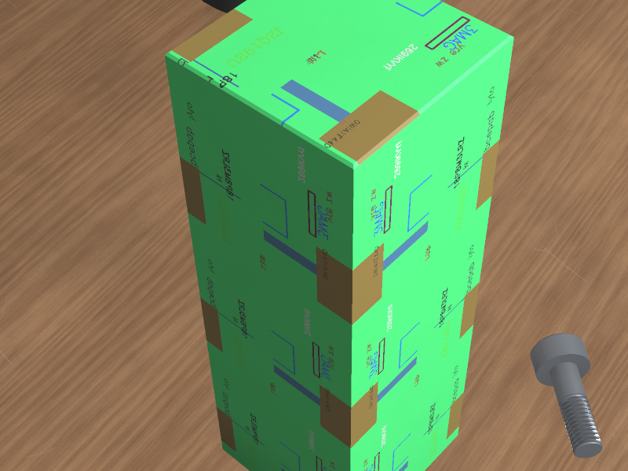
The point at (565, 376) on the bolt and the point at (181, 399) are 159 mm apart.
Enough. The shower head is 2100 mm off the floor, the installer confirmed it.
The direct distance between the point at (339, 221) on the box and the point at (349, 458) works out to 114 mm.
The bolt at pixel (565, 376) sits 465 mm from the camera.
